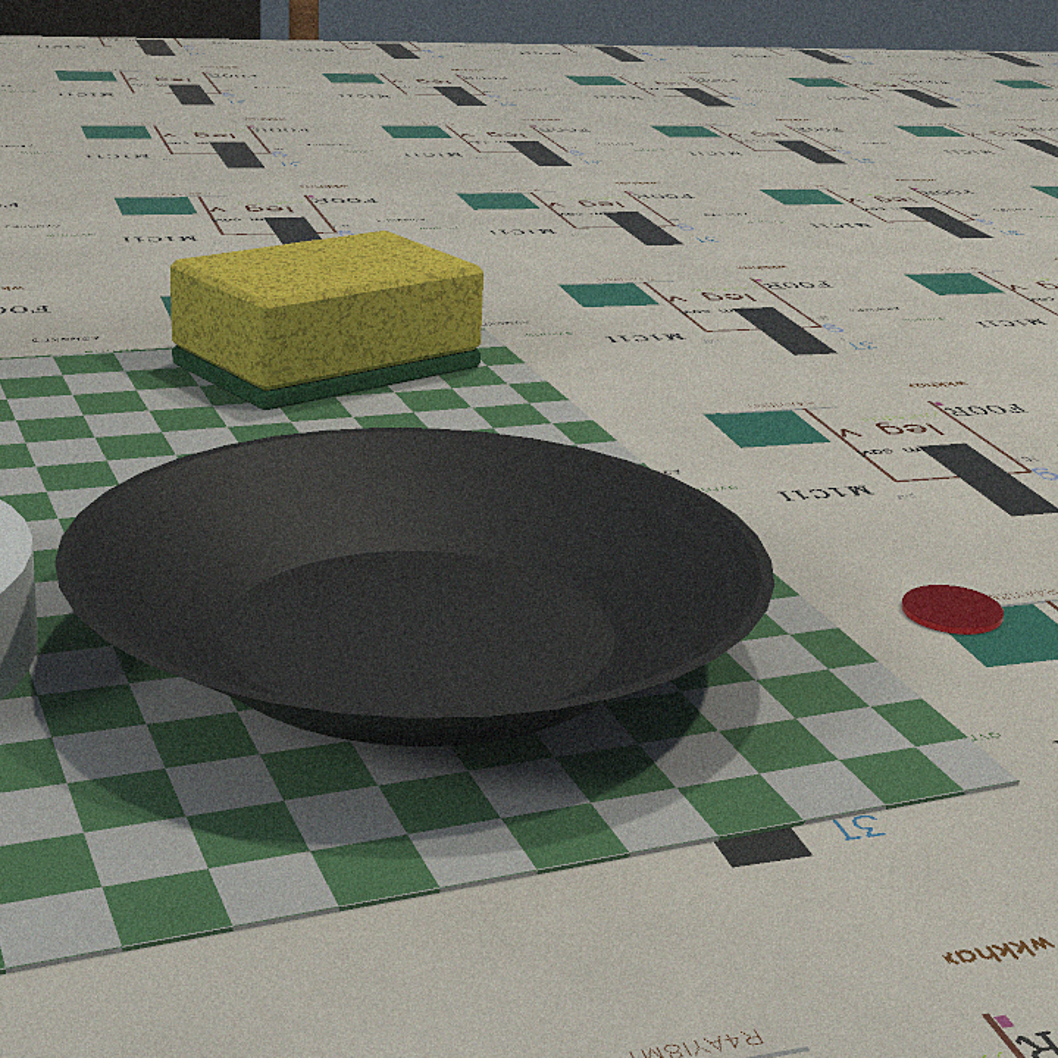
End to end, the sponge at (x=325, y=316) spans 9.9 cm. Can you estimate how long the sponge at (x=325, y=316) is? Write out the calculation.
Real span = 9.9 cm (given)
So the length is 9.9 cm.
